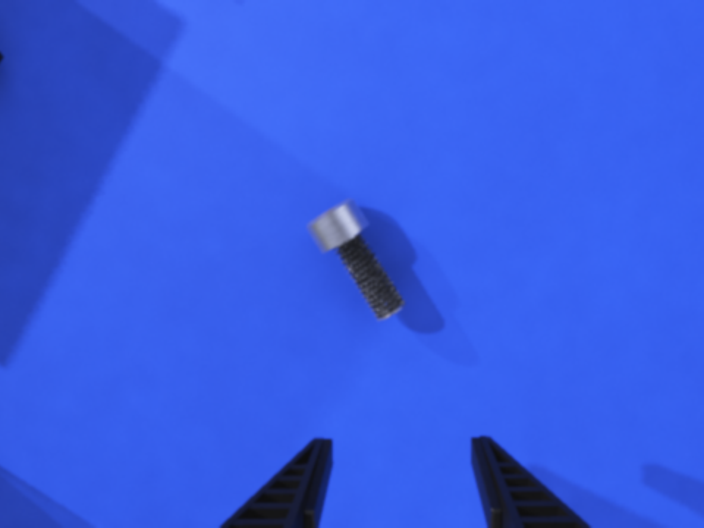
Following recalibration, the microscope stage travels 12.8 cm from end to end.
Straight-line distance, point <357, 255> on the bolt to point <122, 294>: 8.9 cm.
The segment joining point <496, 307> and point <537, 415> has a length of 4.4 cm.
